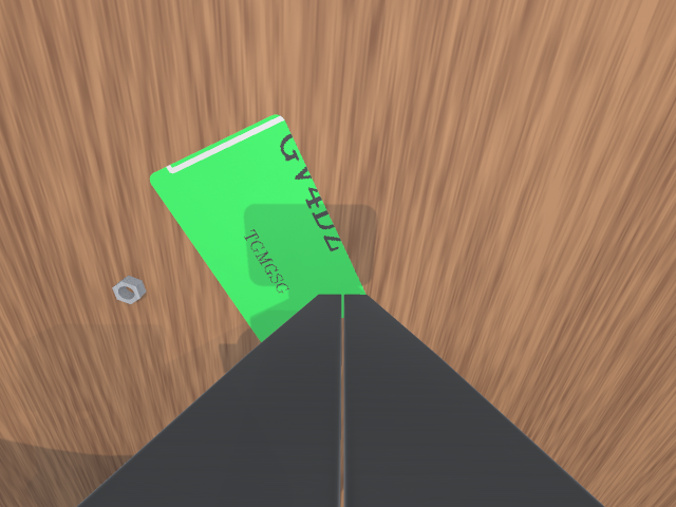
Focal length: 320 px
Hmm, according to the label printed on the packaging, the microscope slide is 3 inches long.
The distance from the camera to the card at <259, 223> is 4.9 inches.
